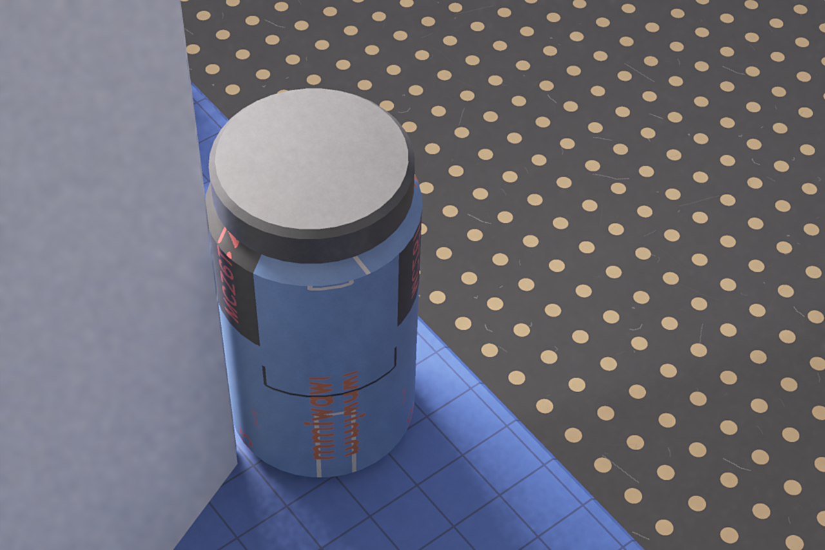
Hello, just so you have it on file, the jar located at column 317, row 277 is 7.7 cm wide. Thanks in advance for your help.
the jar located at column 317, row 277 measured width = 7.7 cm
